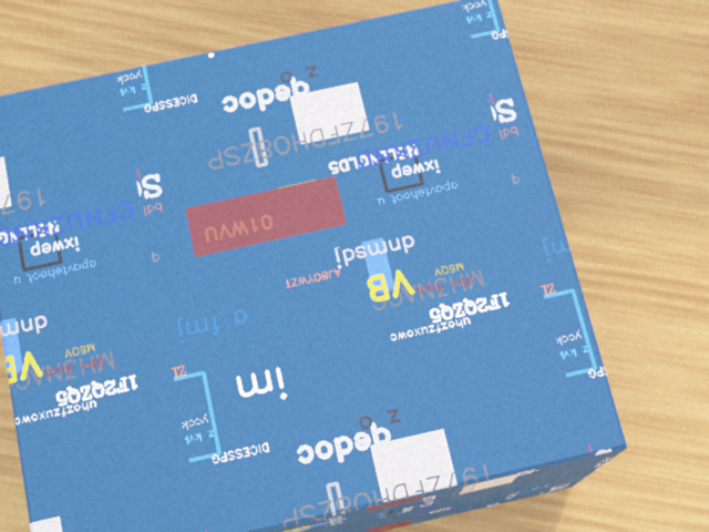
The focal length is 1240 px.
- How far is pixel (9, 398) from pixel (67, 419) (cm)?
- 8.7cm
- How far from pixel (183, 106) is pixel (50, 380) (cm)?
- 7.1cm
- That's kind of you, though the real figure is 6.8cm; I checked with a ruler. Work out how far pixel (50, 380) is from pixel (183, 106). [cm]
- 6.8cm
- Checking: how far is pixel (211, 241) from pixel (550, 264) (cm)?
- 7.4cm
